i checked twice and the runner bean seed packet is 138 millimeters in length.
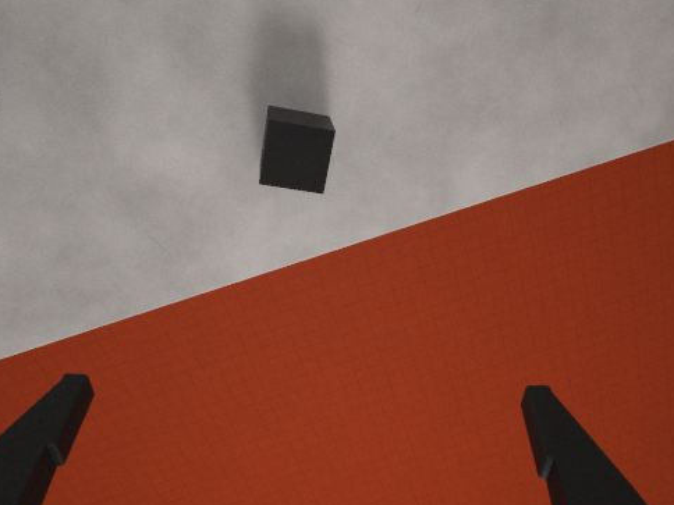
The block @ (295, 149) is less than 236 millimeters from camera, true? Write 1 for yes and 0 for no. 0
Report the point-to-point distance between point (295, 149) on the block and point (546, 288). 1063 millimeters
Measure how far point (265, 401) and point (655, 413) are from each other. 915 millimeters
